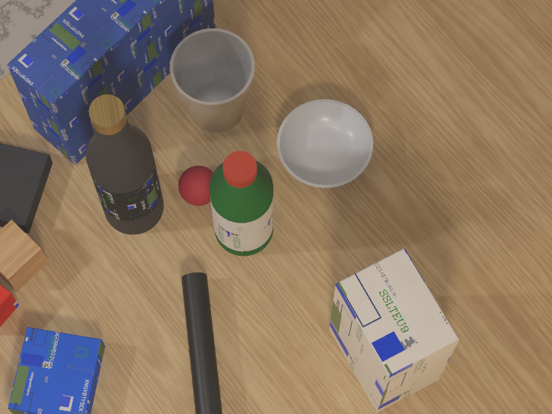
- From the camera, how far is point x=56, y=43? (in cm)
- 123 centimetres or so.
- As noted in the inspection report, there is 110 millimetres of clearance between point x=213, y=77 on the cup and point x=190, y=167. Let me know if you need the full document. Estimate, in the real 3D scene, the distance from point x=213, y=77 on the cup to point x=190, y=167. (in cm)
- Based on your figure, 11 centimetres.
